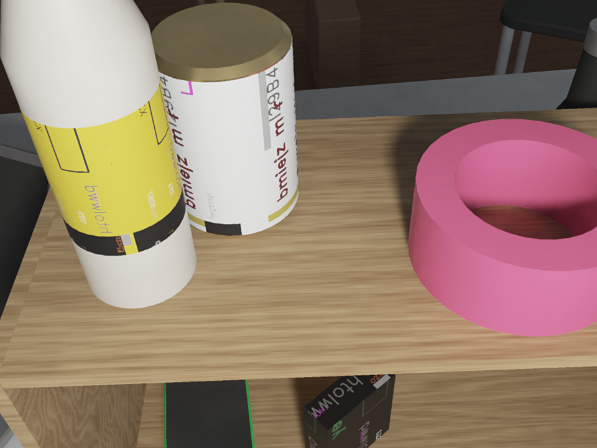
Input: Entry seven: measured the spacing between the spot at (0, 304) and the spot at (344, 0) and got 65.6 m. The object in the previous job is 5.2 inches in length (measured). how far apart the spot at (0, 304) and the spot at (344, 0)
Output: Roughly 65.6 inches. The 65.6 m figure must have the wrong number or unit.
